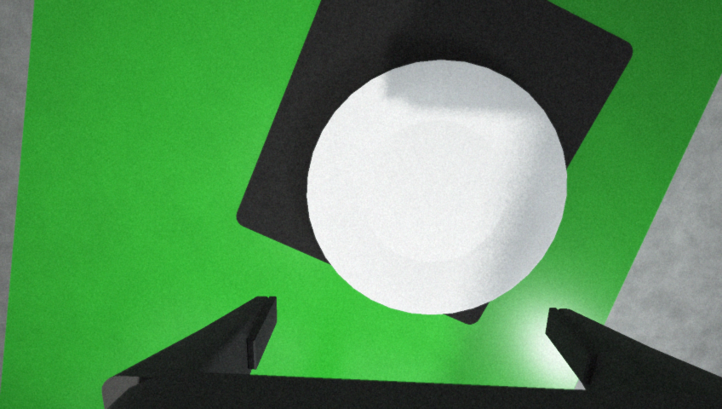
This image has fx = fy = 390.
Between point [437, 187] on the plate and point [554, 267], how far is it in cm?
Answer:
16.2 centimeters
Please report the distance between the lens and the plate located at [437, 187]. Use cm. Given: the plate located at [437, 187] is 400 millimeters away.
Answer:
40 centimeters
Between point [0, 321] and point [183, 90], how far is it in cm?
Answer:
121.3 centimeters
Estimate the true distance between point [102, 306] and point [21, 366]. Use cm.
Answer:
13.4 centimeters
